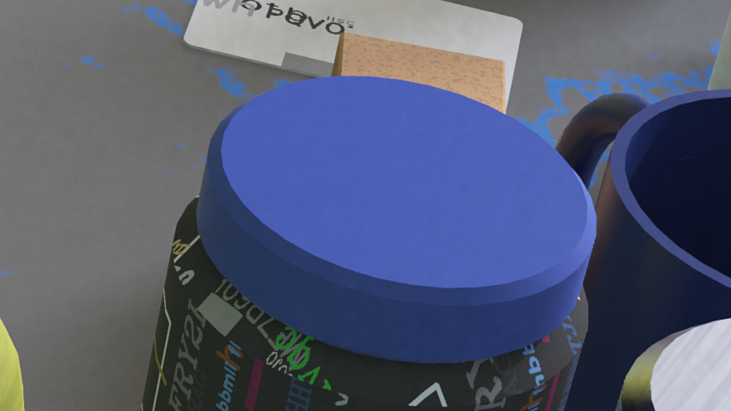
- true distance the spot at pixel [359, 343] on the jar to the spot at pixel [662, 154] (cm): 17.9
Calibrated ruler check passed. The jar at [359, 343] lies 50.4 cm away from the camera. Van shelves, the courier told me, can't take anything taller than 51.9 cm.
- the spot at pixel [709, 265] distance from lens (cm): 69.3
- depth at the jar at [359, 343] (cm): 50.4
